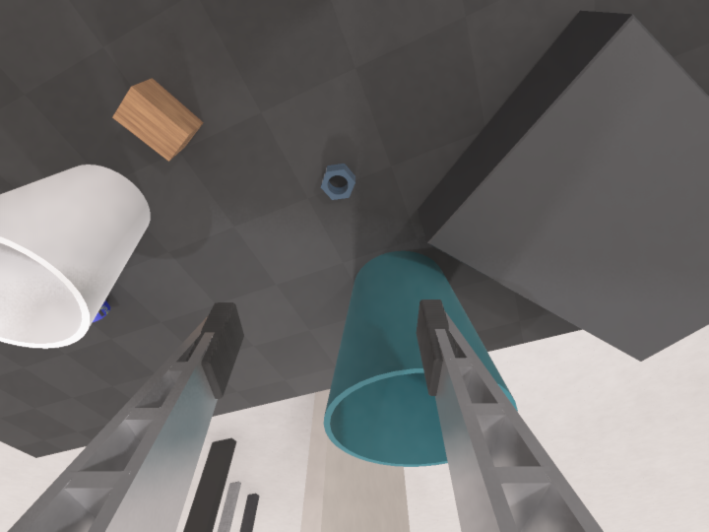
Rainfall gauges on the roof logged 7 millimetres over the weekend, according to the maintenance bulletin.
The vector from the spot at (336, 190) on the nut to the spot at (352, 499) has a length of 1158 millimetres.
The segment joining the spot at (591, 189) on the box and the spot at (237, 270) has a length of 200 millimetres.
